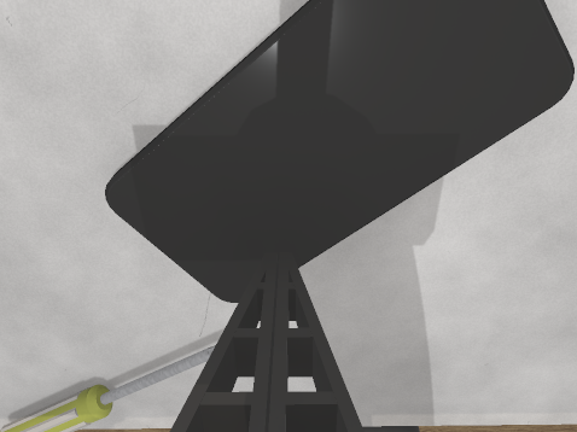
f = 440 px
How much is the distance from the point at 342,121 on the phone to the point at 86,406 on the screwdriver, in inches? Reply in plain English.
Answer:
The distance is about 7in.
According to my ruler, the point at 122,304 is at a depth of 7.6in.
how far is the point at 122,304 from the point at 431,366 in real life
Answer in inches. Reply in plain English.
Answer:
It comes to 5.8in.
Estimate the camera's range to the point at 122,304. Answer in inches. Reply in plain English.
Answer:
That's given as 7.6in.
